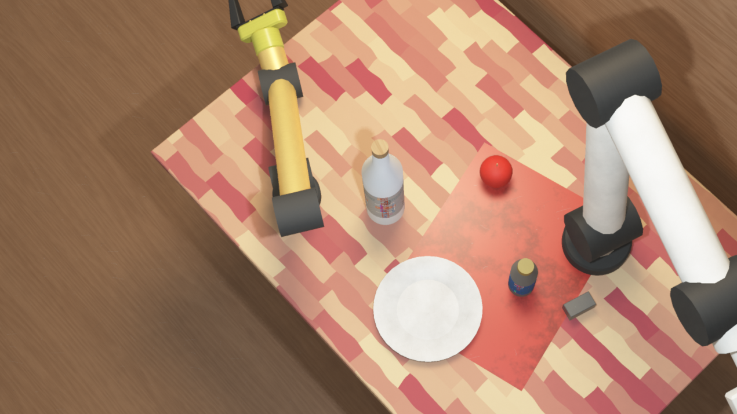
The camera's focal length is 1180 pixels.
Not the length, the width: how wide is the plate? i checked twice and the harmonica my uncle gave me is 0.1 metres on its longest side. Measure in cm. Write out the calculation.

Distance ≈ 224.8 cm
Edge pixels: (375, 295), (480, 322)
Span in pixels = √((480 − 375)² + (322 − 295)²) = 108 px
True span = distance × span in pixels ÷ focal length = 224.8 × 108 ÷ 1180 = 20.6 cm
